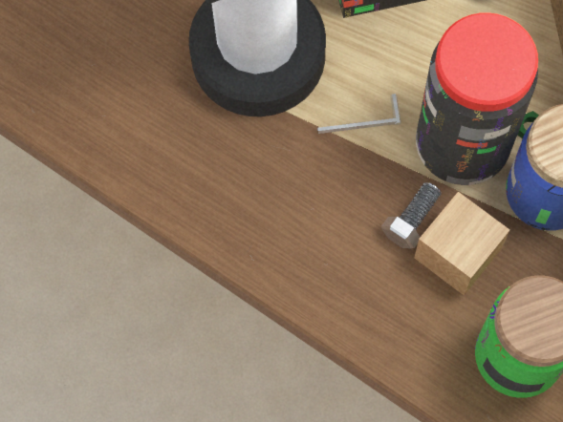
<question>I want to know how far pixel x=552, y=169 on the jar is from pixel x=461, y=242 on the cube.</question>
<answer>8.7 cm</answer>
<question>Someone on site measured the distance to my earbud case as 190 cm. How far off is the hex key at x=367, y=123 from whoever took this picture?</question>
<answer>106 cm</answer>
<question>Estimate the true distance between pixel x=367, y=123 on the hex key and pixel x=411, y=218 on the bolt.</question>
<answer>8.6 cm</answer>
